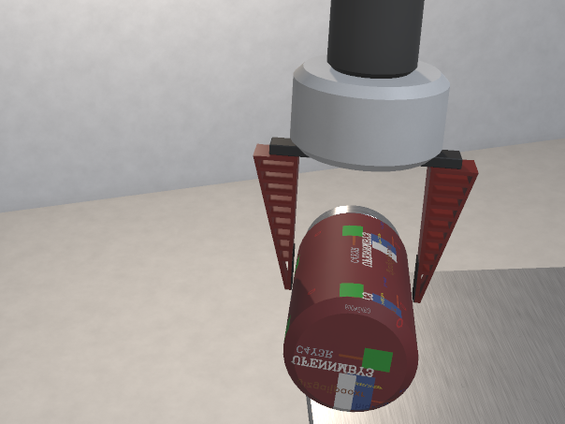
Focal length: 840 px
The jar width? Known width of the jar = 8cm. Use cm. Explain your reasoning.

Real span = 8.0 cm, as given
Answer: 8.0 cm
